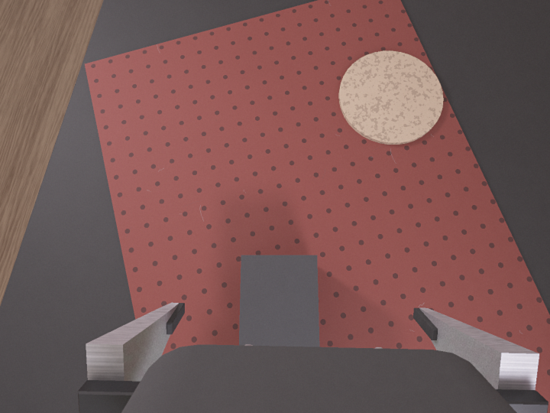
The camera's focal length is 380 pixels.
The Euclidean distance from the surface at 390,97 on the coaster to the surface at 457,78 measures 69 mm.
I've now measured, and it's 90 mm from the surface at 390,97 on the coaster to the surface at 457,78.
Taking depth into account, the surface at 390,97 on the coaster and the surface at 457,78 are 90 mm apart.
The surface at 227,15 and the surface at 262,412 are 496 mm apart.
